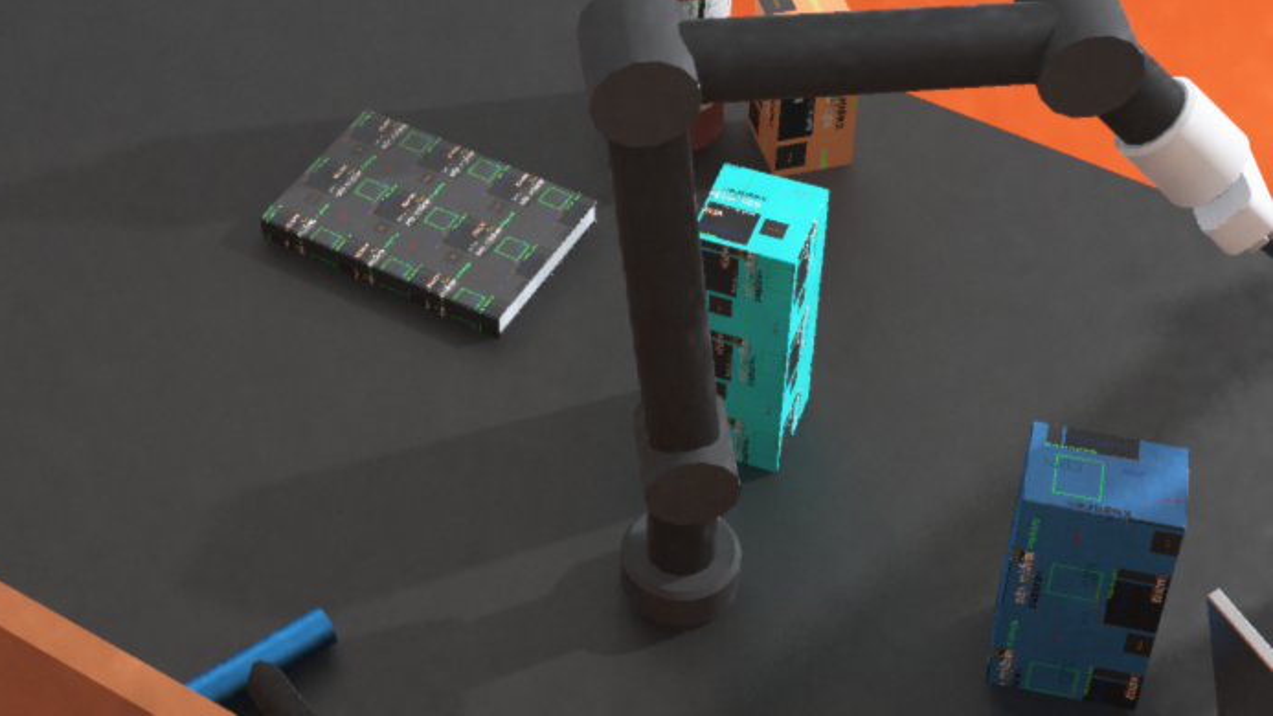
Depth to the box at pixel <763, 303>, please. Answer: 1.56 metres
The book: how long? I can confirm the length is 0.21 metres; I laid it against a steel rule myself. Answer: 0.21 metres
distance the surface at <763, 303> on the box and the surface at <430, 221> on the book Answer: 0.34 metres
